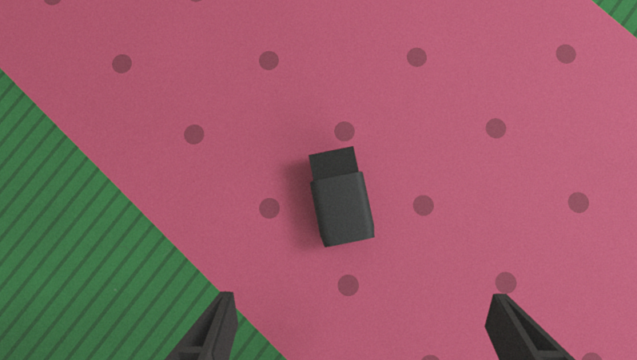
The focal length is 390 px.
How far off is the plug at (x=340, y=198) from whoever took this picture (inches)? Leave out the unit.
7.5

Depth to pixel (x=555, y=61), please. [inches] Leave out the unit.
8.3

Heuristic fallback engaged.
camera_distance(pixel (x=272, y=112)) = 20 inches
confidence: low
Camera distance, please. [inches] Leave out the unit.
8.3

